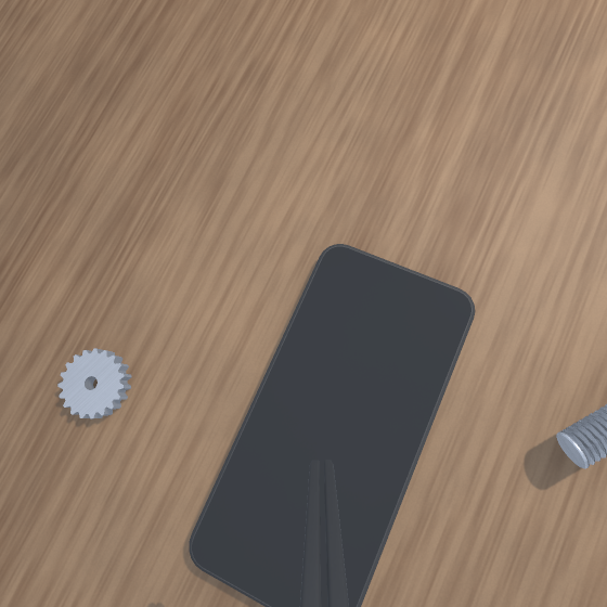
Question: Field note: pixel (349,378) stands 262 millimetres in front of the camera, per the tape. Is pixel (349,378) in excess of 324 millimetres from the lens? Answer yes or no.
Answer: no

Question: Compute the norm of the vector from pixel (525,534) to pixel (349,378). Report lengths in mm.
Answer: 125 millimetres

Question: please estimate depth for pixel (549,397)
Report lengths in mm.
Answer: 259 millimetres

